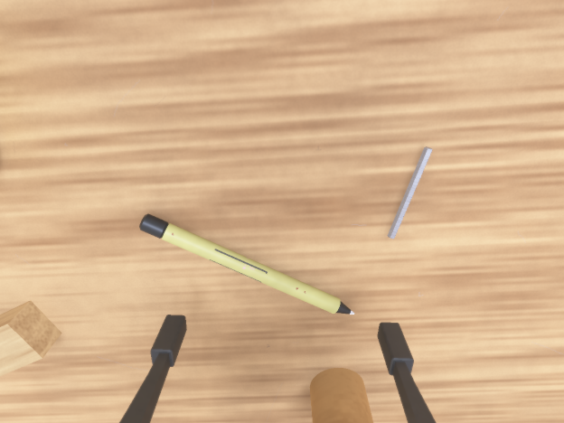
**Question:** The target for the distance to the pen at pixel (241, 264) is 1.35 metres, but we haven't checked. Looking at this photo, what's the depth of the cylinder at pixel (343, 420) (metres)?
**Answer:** 0.178

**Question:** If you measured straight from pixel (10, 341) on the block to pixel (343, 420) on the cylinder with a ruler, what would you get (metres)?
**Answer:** 0.166

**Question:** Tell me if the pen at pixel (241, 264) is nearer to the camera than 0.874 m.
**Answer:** Yes

